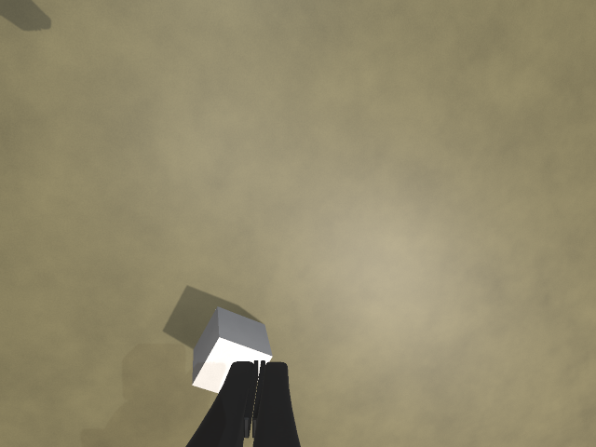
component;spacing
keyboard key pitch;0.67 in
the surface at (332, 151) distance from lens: 12 in.
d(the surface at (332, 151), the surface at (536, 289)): 10 in.
